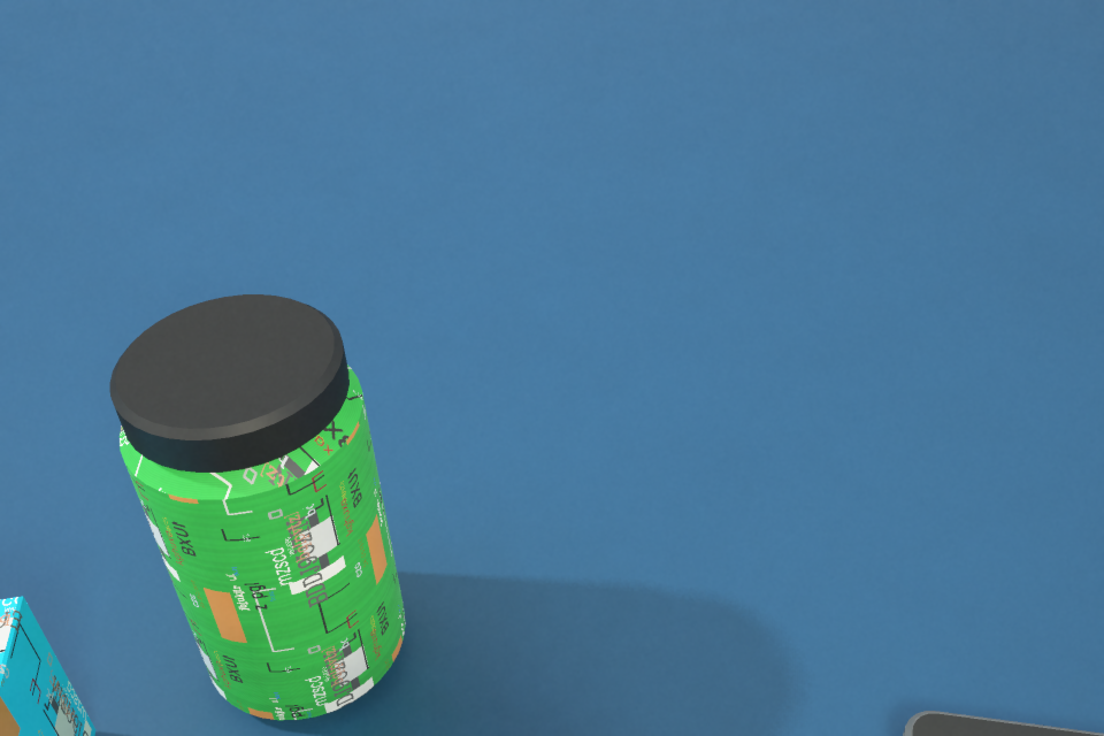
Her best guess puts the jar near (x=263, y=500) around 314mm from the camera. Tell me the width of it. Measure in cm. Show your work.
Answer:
Depth ≈ 29.5 cm
Edges: (159, 549), (375, 463)
Apparent span = √((375 - 159)² + (549 - 463)²) = 232 px
Focal length ≈ 1060 px
True span = depth × apparent span / focal length = 29.5 × 232 / 1060 = 6.5 cm
